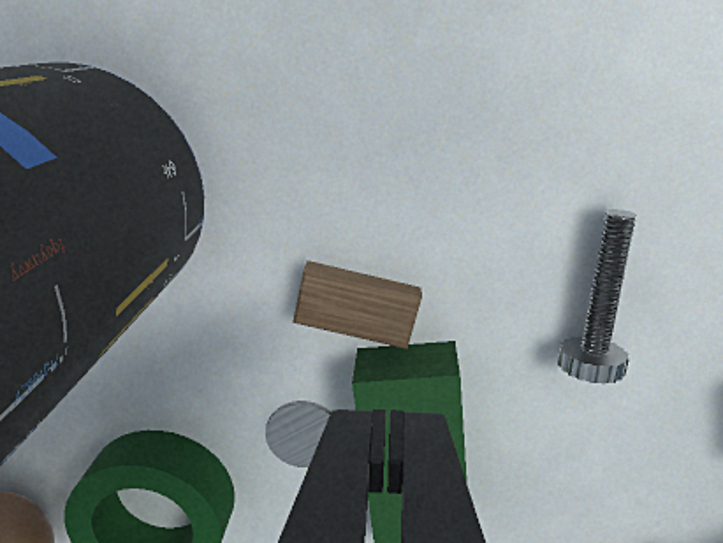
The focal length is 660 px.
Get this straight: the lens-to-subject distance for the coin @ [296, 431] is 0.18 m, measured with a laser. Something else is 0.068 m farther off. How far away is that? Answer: 0.248 m
